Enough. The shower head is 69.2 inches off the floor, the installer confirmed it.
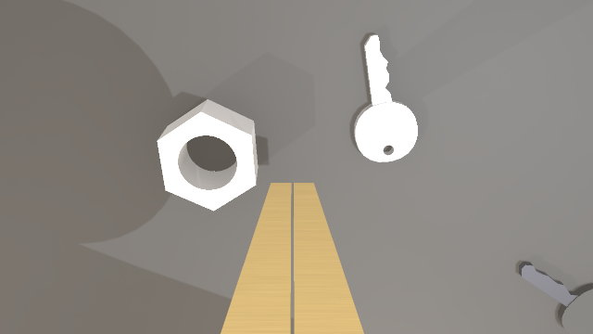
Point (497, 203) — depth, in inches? ~7.9 inches.
